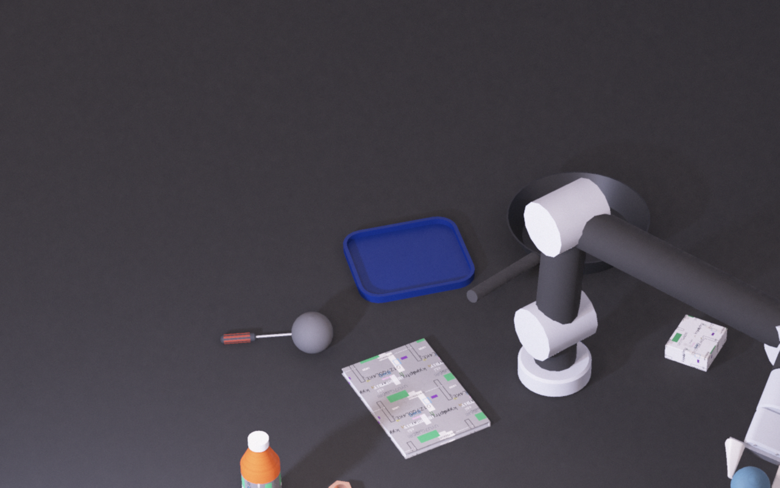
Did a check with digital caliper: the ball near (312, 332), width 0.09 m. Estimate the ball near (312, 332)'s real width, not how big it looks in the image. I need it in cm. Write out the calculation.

Actual size = 9.0 cm (as stated)
No estimate is needed, so the answer is 9.0 cm.
